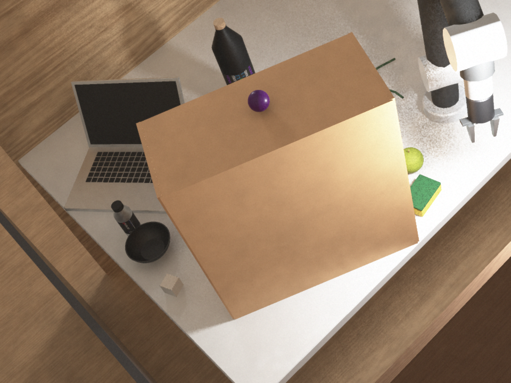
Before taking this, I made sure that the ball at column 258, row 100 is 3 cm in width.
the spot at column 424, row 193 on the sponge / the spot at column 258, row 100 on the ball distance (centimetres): 42
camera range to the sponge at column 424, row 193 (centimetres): 130
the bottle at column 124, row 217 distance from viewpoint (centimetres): 139
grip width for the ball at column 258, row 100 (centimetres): 3
